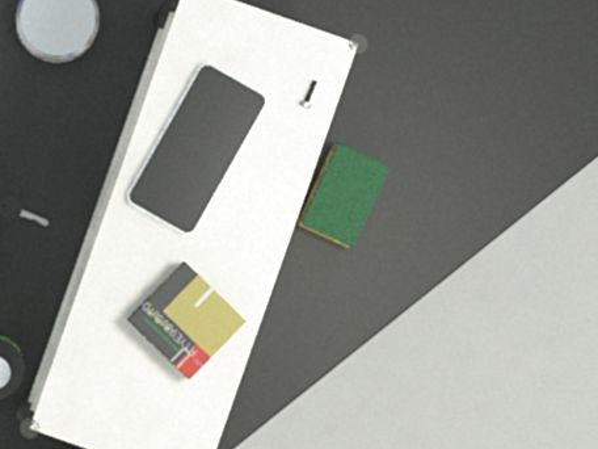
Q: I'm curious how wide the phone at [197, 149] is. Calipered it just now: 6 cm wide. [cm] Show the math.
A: Actual span = 6.0 cm (given)
There's nothing to calculate: the width is 6.0 cm.
